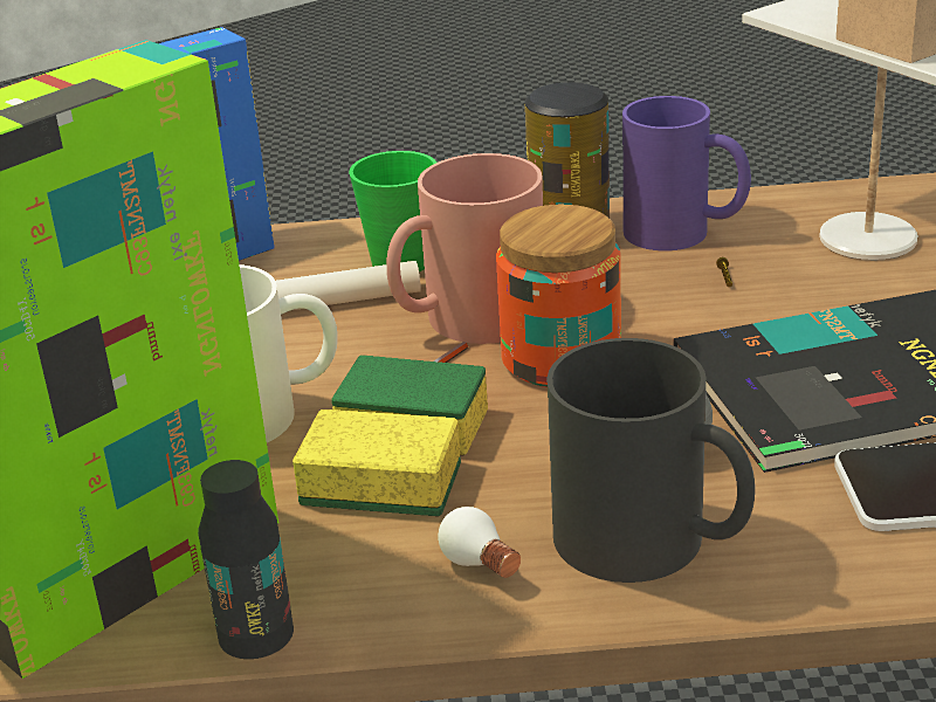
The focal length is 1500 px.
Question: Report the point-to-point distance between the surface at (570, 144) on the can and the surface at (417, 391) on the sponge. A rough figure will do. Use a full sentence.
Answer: The segment joining the surface at (570, 144) on the can and the surface at (417, 391) on the sponge has a length of 11 inches.

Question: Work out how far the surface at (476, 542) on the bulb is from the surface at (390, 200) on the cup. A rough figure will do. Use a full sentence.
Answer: Going straight from the surface at (476, 542) on the bulb to the surface at (390, 200) on the cup covers 15 inches.

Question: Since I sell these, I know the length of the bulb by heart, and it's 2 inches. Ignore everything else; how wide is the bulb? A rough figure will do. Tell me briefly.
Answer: The true width of the bulb is 1 inch.

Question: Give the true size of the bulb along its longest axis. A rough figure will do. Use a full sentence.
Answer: The span of the bulb along its longest direction is 2 inches.

